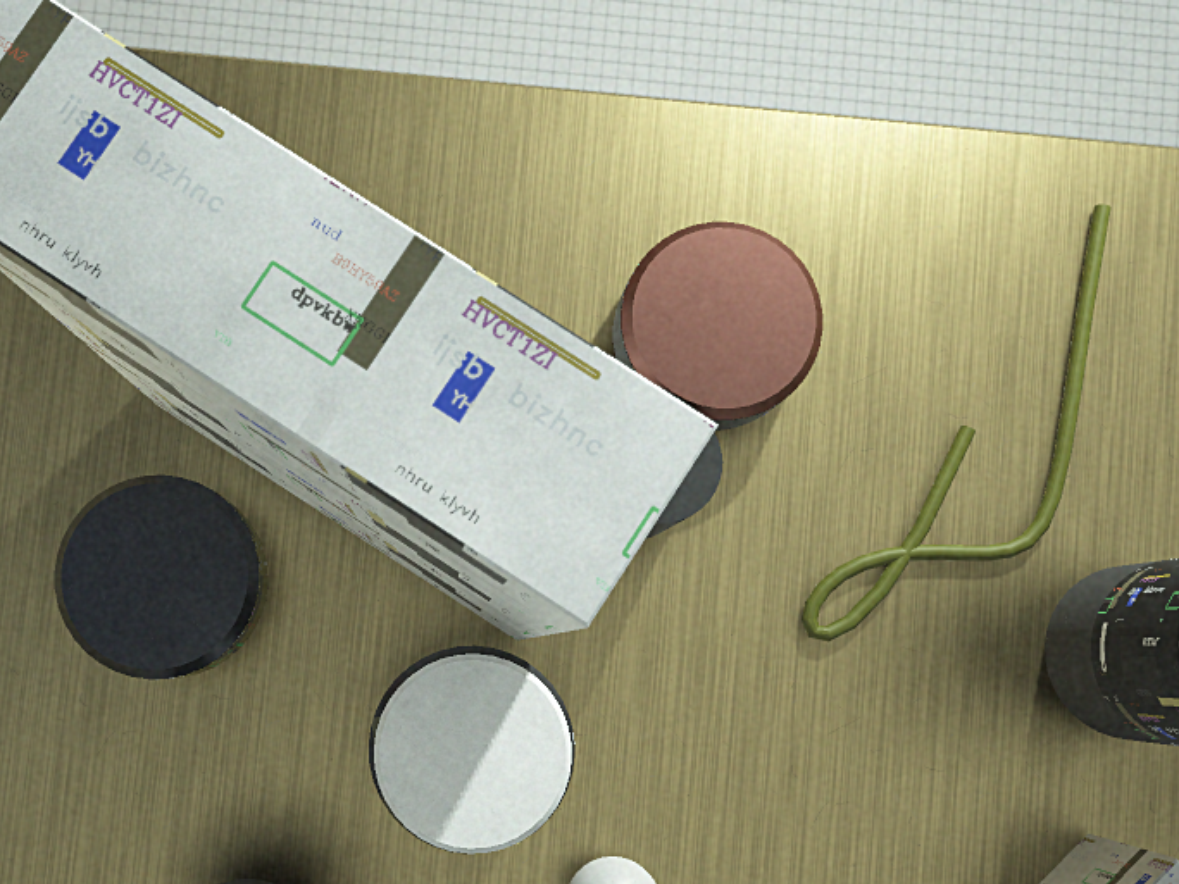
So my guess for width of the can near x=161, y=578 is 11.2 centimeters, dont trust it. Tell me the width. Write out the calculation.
Distance from the camera ≈ 52.6 cm
Edges: (56, 577), (268, 577)
Span in the image = 268 - 56 = 212 px
Focal length ≈ 1280 px
True span = distance from the camera × span in the image / focal length = 52.6 × 212 / 1280 = 8.7 cm
